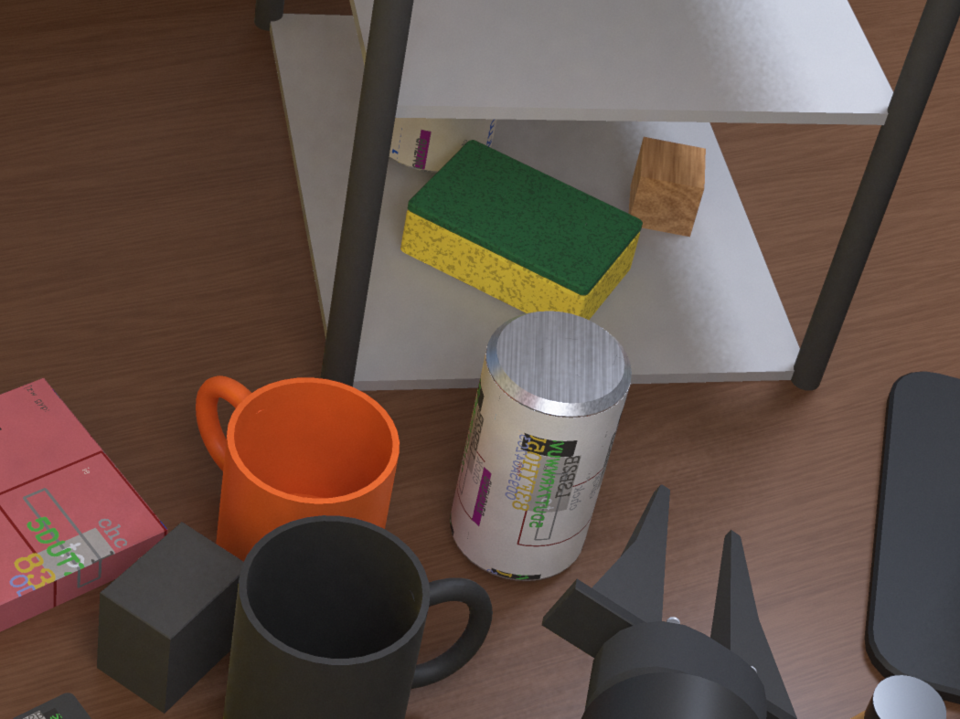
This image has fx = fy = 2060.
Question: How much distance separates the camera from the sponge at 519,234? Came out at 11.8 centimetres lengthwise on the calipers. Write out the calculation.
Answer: True span = 11.8 cm (as stated)
Endpoints: (421, 188), (618, 283)
Span in pixels = √((618 - 421)² + (283 - 188)²) = 219 px
Distance from the camera = focal length · true span / span in pixels = 2060 · 11.8 / 219 = 111.0 cm
